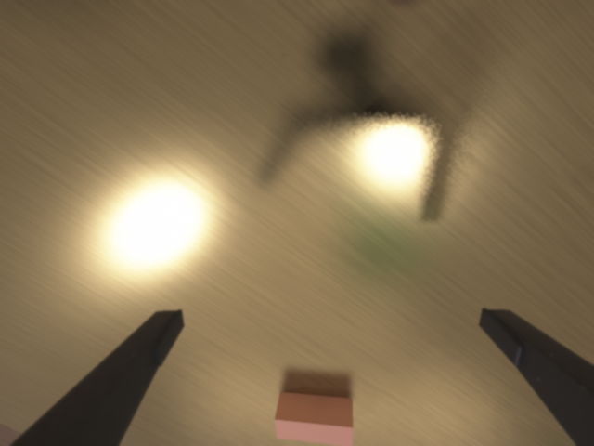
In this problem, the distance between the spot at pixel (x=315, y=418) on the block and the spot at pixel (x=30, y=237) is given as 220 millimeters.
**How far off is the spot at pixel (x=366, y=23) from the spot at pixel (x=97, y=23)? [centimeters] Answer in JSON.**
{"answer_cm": 11.3}

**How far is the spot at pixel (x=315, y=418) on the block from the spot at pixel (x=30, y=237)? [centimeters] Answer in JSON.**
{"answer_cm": 22}

